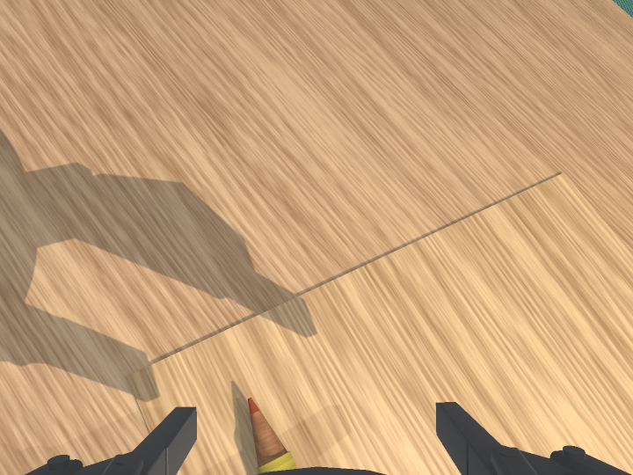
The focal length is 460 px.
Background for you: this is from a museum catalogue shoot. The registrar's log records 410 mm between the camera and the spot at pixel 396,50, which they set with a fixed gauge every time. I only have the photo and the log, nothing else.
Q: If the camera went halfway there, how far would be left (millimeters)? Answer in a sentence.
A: It works out to 205 mm.
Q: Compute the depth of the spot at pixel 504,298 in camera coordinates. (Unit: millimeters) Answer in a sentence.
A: The depth is 309 mm.
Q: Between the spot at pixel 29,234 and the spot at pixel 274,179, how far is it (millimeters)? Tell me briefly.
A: Straight line: 140 mm.
